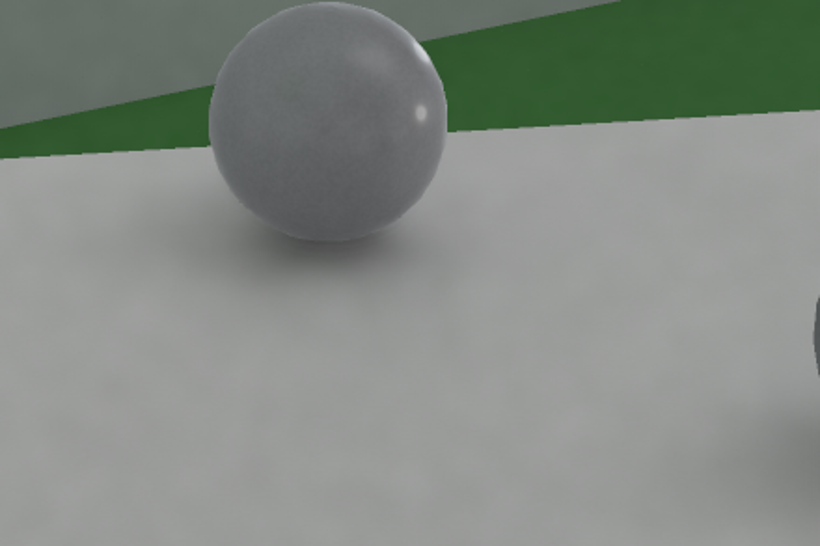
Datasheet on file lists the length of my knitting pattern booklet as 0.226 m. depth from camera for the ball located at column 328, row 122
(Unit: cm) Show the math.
Actual size ~ 4.2 cm
Edge pixels: (209, 122), (446, 122)
Size in pixels = 446 - 209 = 237 px
Focal length ~ 2710 px
Distance = focal length * actual size / size in pixels = 2710 * 4.2 / 237 = 48.0 cm
